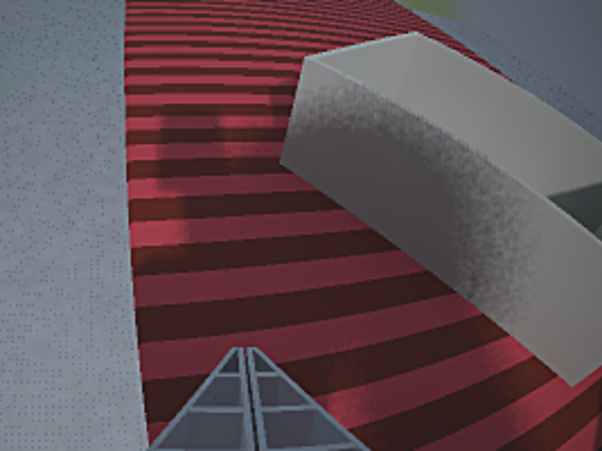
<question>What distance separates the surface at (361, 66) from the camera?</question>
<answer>The depth is 0.253m.</answer>
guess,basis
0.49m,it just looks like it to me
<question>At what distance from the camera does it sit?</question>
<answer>Roughly 0.253m from the viewpoint.</answer>
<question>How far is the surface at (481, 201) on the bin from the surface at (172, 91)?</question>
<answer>Straight line: 0.225m.</answer>
